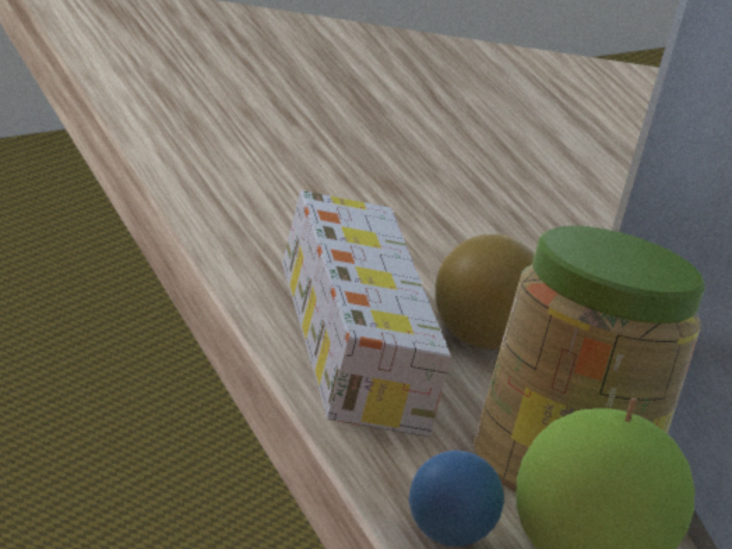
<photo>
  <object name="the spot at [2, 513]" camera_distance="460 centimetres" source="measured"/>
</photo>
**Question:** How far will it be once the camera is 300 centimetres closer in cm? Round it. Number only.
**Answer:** 160

